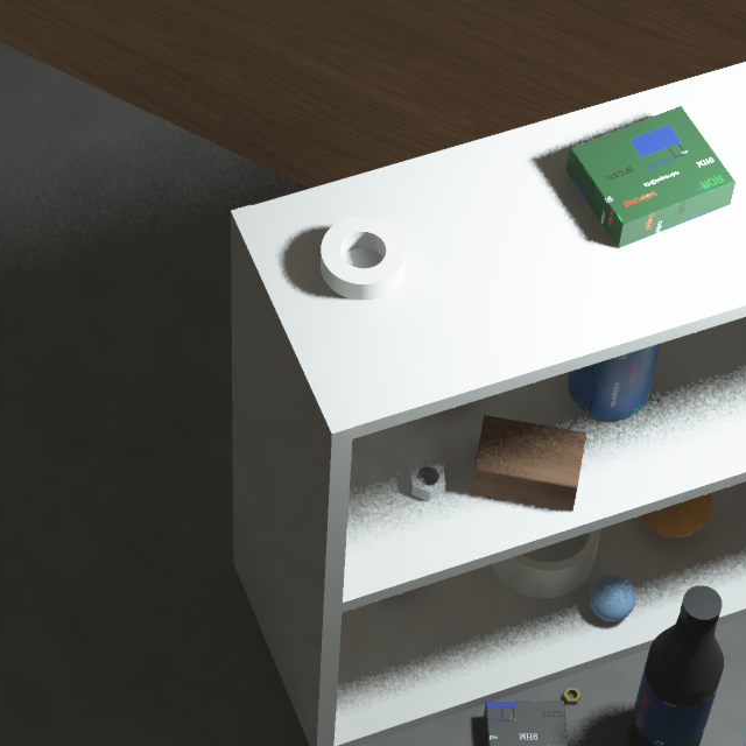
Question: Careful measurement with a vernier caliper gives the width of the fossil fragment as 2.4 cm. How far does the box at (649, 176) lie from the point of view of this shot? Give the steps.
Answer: Physical size: about 9.7 cm
Edges: (587, 201), (713, 151)
Size in pixels = sqrt((713 - 587)^2 + (201 - 151)^2) = 136 px
Focal length: about 2720 px
Distance from the camera = focal length * physical size / size in pixels = 2720 * 9.7 / 136 = 194.0 cm
